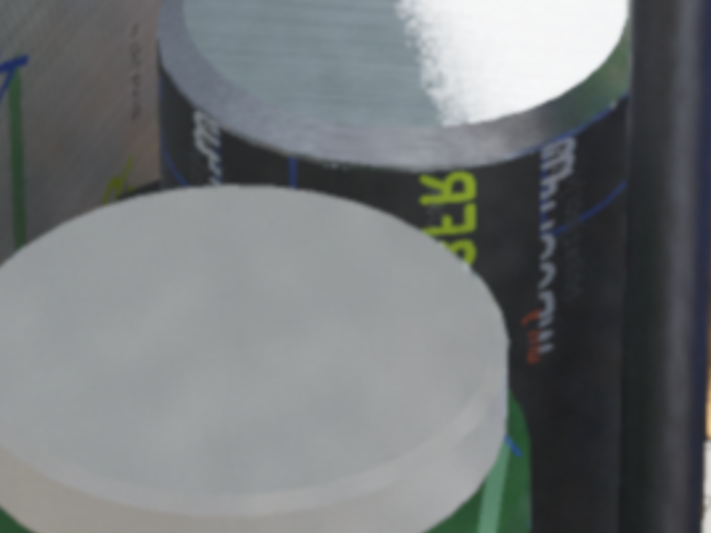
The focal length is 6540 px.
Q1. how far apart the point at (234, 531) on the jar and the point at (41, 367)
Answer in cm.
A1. 4.1

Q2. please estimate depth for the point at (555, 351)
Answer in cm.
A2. 97.6

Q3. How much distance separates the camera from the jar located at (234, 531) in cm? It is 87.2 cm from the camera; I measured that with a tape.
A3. 87.2

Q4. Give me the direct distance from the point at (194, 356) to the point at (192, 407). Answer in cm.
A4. 1.2

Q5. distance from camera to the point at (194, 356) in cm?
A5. 89.6

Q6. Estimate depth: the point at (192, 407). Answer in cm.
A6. 88.7

